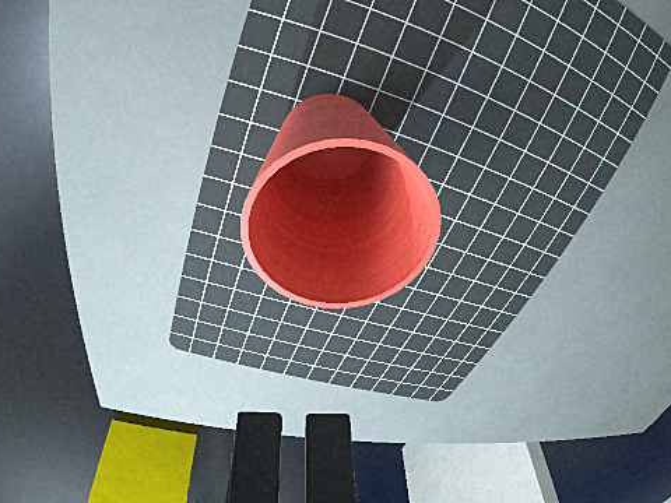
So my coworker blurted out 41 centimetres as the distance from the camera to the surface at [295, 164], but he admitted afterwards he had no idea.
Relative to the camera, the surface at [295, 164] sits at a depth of 25.6 centimetres.
